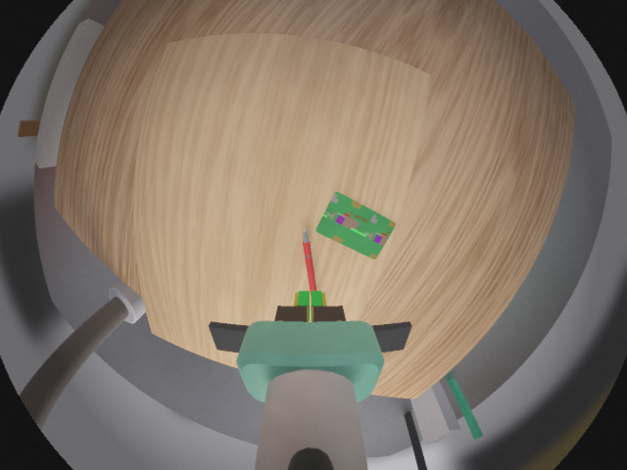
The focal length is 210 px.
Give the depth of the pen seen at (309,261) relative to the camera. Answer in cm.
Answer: 25.1 centimetres.
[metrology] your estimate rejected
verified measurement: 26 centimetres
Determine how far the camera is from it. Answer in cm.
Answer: 26 centimetres.
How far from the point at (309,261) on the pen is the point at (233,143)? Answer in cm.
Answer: 17.6 centimetres.
